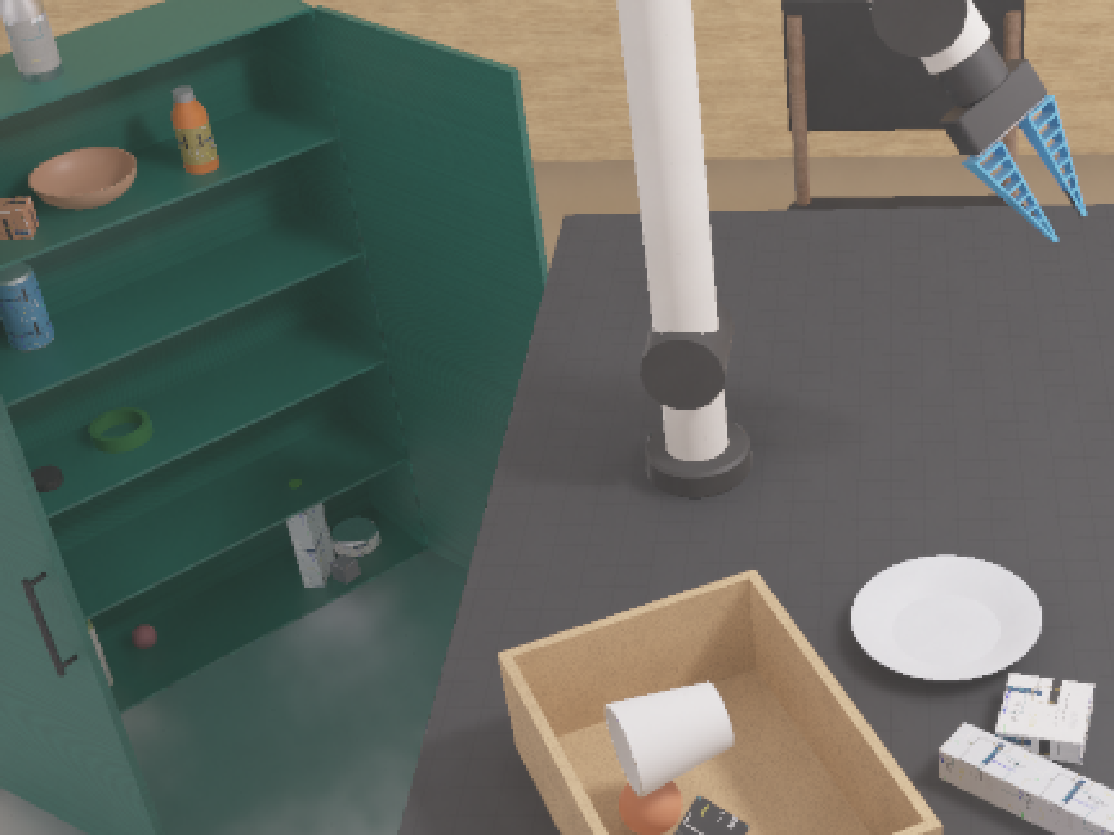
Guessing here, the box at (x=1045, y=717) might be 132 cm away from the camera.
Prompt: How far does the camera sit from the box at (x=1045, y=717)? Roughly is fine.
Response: 181 cm

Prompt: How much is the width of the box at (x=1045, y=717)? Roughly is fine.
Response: 8 cm

